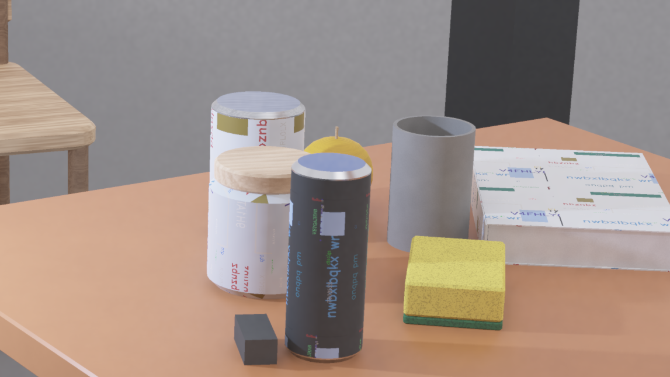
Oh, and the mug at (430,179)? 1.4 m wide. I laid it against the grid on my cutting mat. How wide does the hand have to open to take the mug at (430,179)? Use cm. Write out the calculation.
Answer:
1.4 m can't be right, so I'll go by the picture.
Depth ≈ 149.7 cm
Opposite edges: (389, 182), (471, 186)
Span in pixels = √((471 − 389)² + (186 − 182)²) = 82 px
Focal length ≈ 1900 px
Physical span = depth × span in pixels / focal length = 149.7 × 82 / 1900 = 6.5 cm
